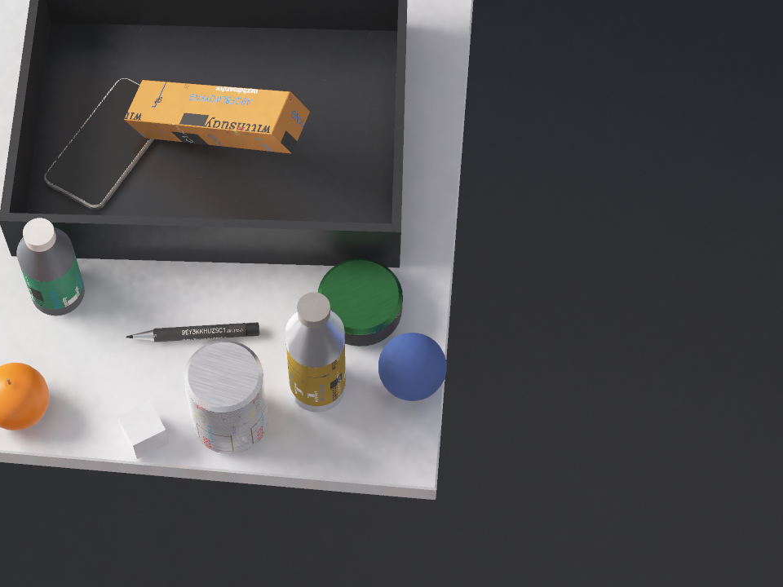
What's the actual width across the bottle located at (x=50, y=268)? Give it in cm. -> 5 centimetres
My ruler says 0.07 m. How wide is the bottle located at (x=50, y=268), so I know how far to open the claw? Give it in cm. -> 7 centimetres
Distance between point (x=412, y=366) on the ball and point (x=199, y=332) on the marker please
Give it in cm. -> 30 centimetres
